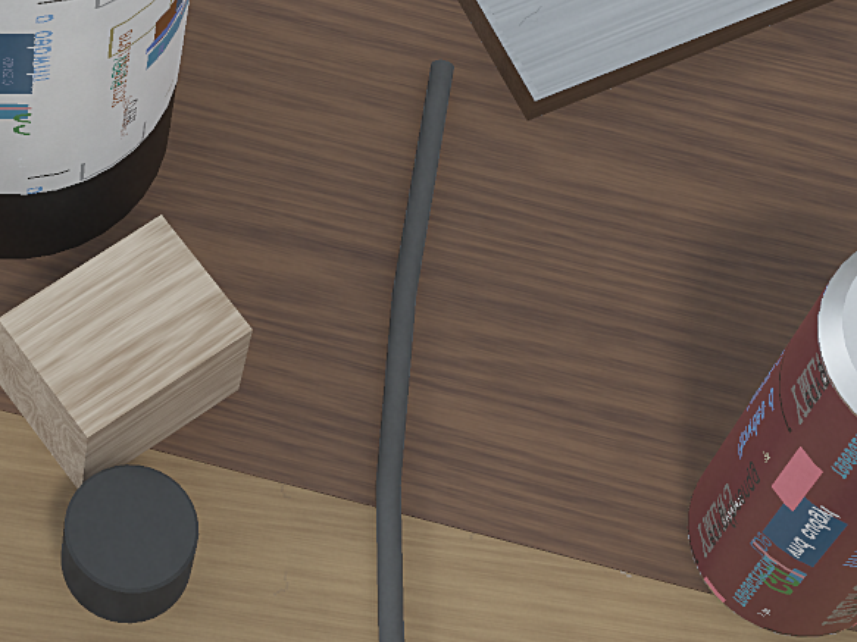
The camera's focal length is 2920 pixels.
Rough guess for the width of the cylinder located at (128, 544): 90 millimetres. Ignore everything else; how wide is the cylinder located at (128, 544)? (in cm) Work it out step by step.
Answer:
Depth ~ 71.1 cm
Endpoints: (64, 530), (193, 556)
Span in the image = sqrt((193 - 64)**2 + (556 - 530)**2) = 132 px
True span = depth * span in the image / focal length = 71.1 * 132 / 2920 = 3.2 cm
